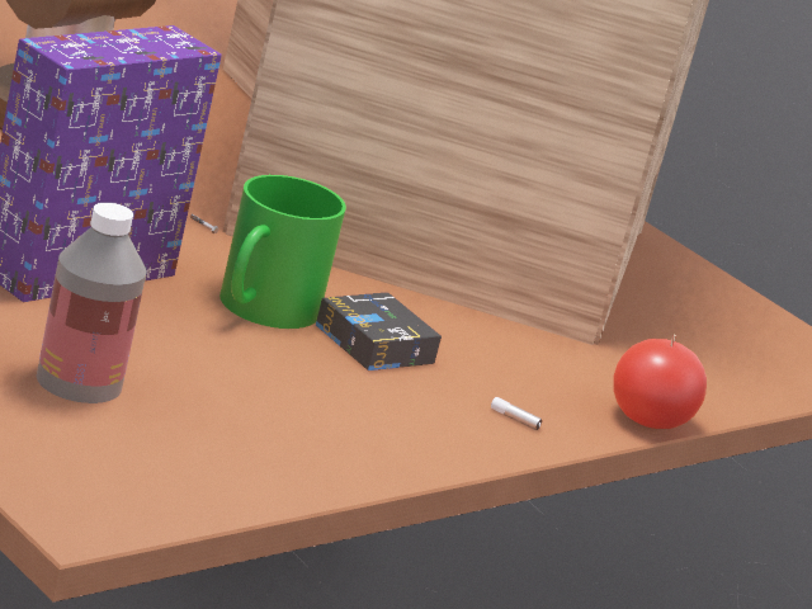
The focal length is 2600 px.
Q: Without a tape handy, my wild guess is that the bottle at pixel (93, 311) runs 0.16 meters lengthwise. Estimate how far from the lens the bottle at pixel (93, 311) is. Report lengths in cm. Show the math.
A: Actual size ≈ 15.5 cm
Endpoints: (75, 401), (114, 204)
Size in pixels = √((114 - 75)² + (401 - 204)²) = 201 px
Distance = focal length × actual size / size in pixels = 2600 × 15.5 / 201 = 200.5 cm
